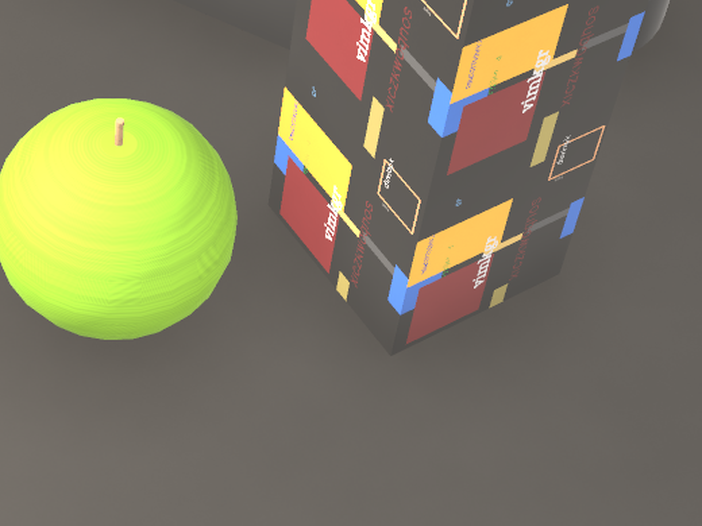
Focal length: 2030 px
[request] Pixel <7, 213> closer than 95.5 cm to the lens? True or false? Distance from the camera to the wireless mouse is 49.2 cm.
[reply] true
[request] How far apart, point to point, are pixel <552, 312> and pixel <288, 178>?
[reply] I get 10 cm.
